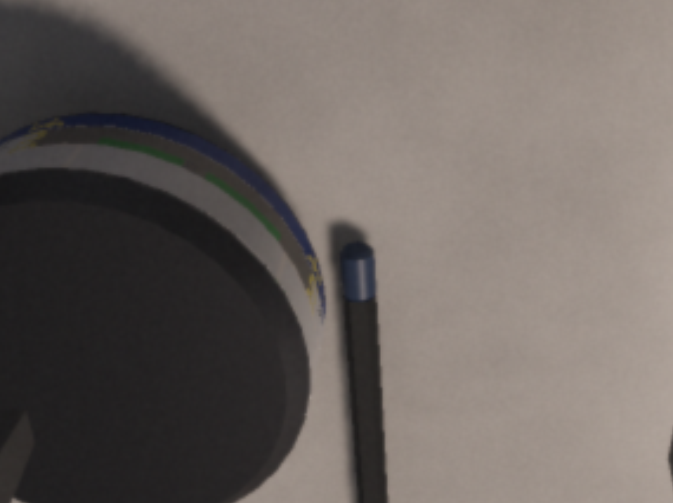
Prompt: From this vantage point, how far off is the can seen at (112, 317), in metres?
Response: 0.2 m.

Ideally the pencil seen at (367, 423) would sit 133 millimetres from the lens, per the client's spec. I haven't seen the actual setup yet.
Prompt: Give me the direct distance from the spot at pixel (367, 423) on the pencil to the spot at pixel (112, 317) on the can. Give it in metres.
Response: 0.07 m.

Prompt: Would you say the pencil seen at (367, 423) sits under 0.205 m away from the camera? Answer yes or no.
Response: No.

